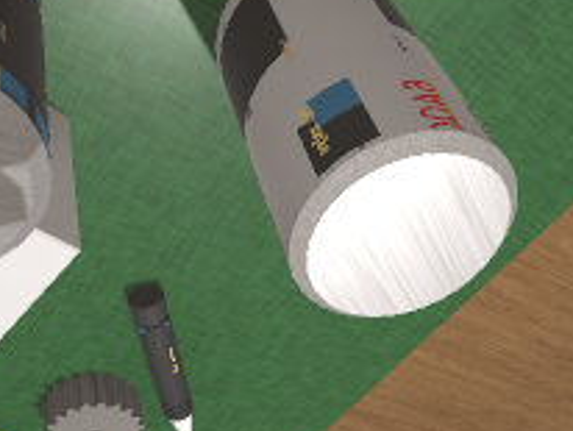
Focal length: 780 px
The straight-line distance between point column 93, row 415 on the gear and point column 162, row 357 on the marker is 5.1 cm.
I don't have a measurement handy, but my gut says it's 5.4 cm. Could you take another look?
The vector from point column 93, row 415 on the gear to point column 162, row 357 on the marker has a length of 5.1 cm.
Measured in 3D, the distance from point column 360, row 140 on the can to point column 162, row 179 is 15 cm.
